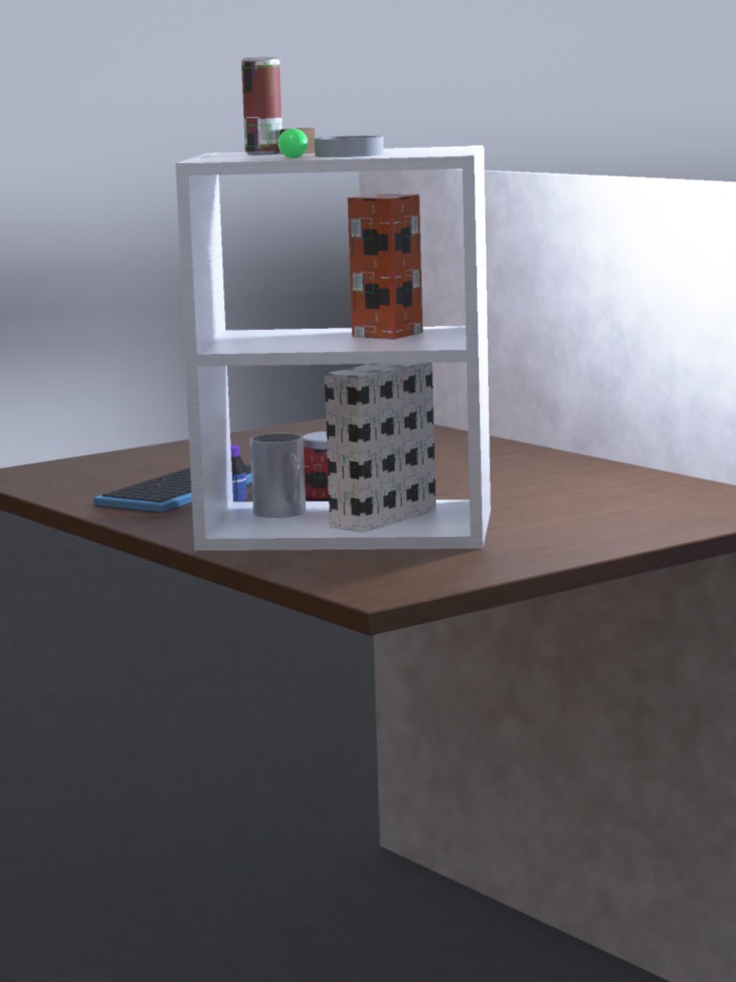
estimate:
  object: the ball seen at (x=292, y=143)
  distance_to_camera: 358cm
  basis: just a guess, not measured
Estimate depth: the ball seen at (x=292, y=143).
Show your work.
Real span ≈ 3.9 cm
Edges: (278, 143), (307, 143)
Span in the image = 307 − 278 = 29 px
Focal length ≈ 2190 px
Depth = focal length × real span ÷ span in the image = 2190 × 3.9 ÷ 29 = 294.5 cm
